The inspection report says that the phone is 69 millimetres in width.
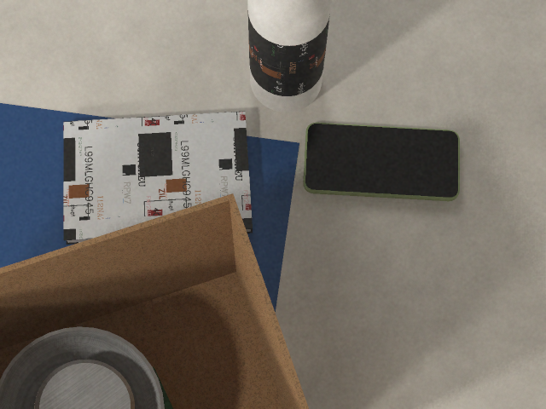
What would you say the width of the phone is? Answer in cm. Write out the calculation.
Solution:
True span ≈ 6.9 cm, as given
There's nothing to calculate: the width is 6.9 cm.
